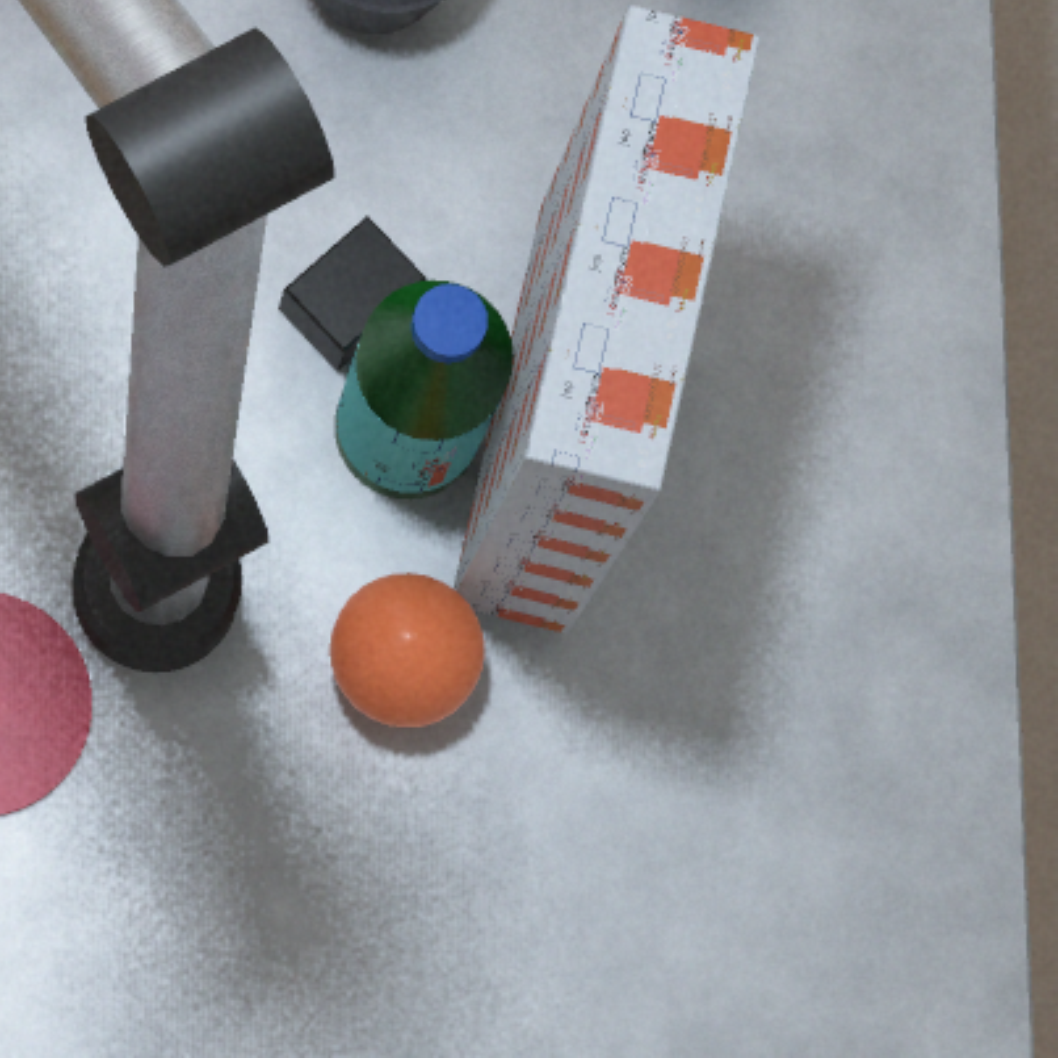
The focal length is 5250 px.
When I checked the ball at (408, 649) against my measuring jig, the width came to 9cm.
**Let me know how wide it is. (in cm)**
9cm

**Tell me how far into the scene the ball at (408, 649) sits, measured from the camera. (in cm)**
309cm

